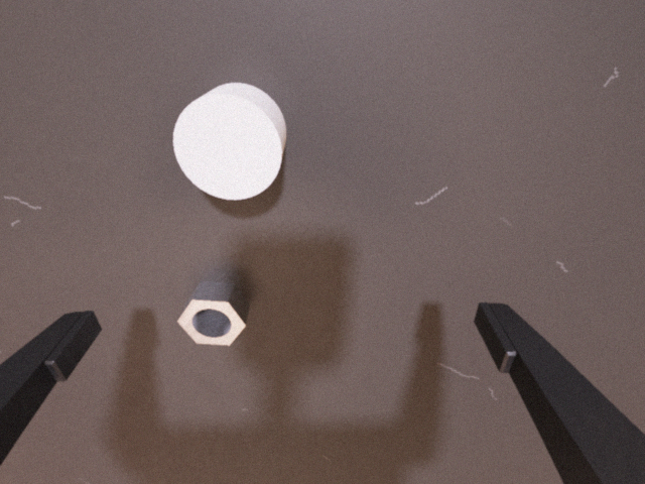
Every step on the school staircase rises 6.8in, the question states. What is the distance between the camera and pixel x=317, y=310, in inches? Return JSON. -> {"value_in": 5.1}
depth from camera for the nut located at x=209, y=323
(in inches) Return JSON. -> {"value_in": 5}
